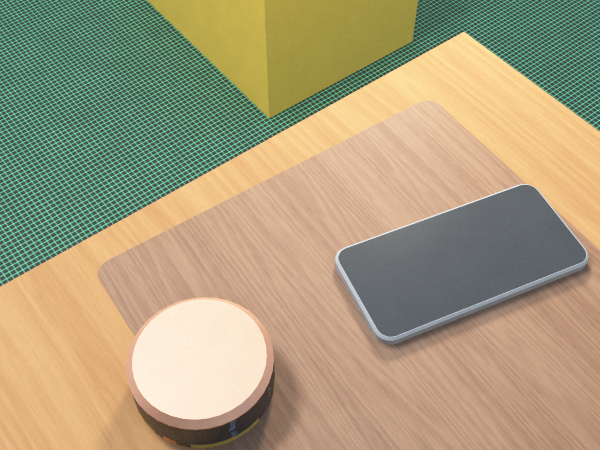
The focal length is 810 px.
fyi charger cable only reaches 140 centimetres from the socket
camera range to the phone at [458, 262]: 53.7 centimetres
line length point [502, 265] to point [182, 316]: 21.2 centimetres
